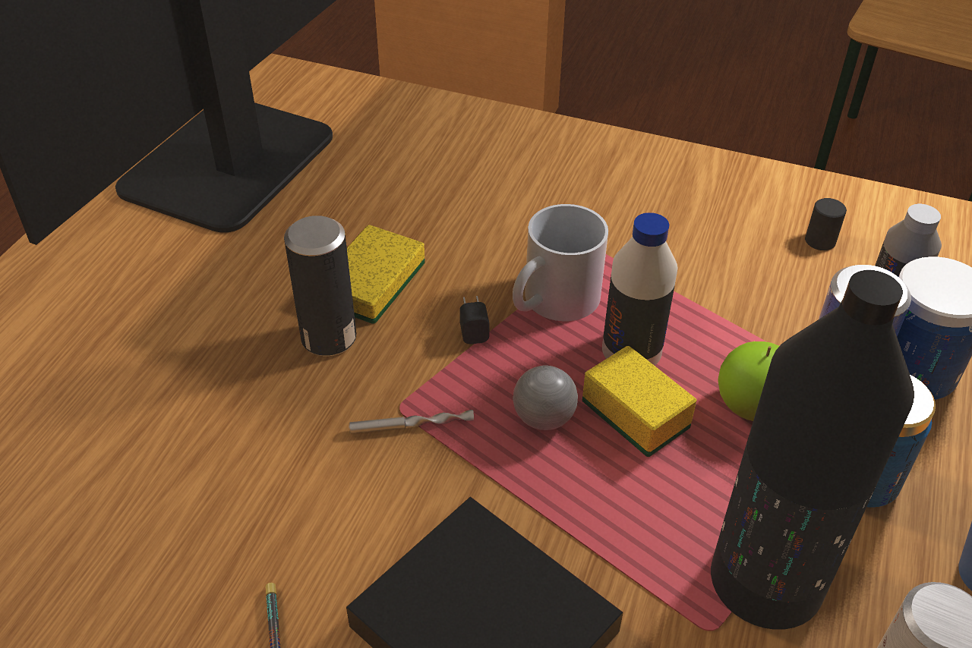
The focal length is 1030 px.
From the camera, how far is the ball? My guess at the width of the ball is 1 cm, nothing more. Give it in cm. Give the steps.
Physical size ≈ 5.5 cm
Endpoints: (513, 397), (577, 397)
Apparent size = 577 - 513 = 64 px
Depth = focal length × physical size / apparent size = 1030 × 5.5 / 64 = 88.5 cm
